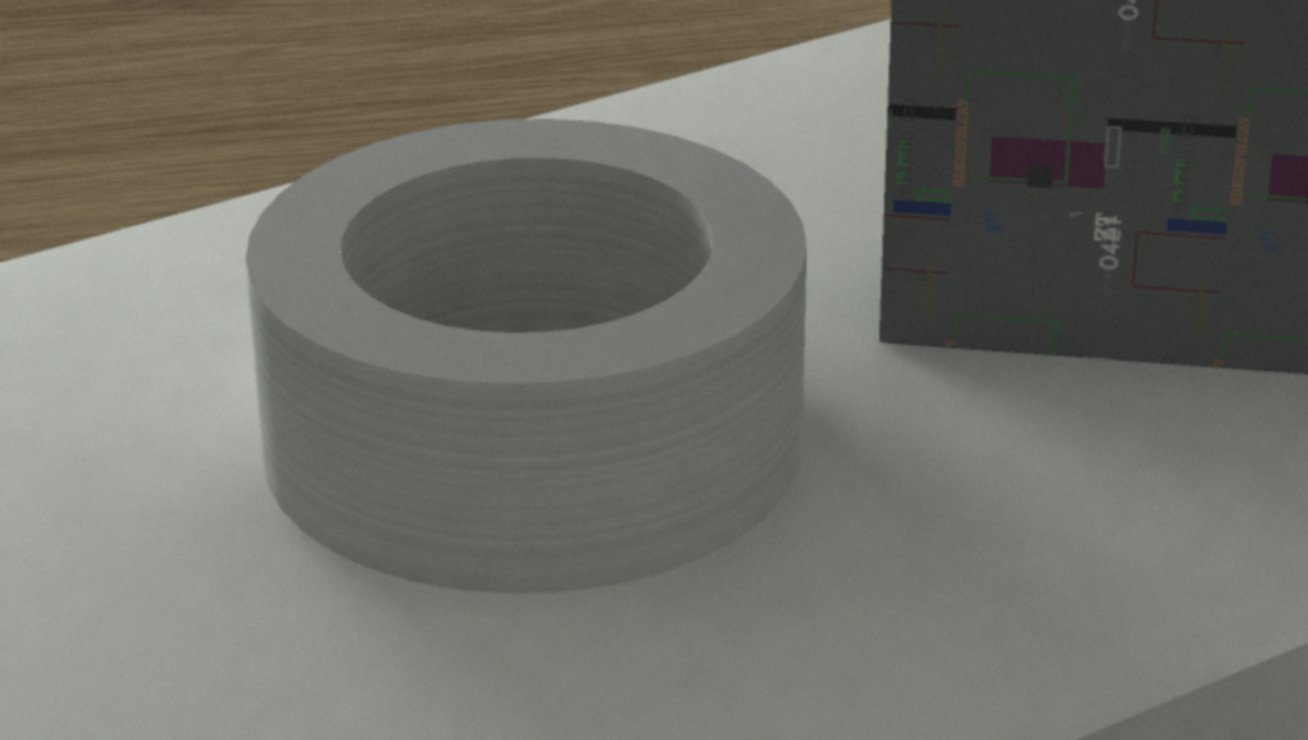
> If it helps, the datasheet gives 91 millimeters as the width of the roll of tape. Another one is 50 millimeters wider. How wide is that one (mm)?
141 millimeters
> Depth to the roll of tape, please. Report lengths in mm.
478 millimeters
